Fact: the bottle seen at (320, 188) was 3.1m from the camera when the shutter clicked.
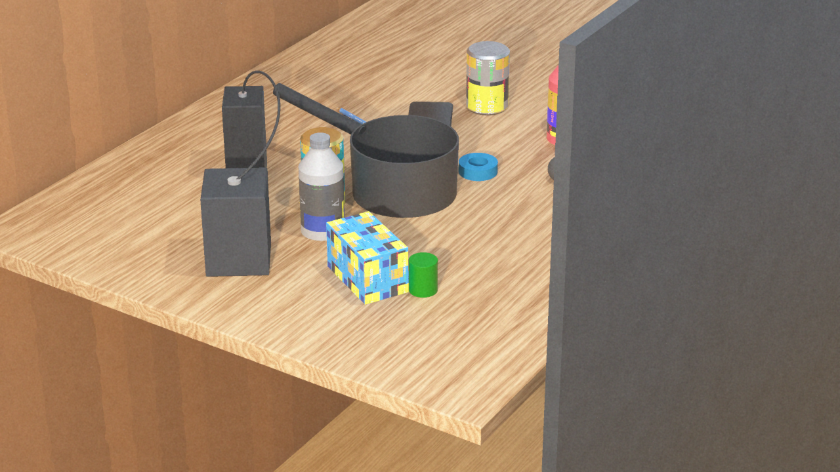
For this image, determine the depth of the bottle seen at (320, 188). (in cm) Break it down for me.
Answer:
Depth = 310.0 cm (your figure)
Answer: 310.0 cm
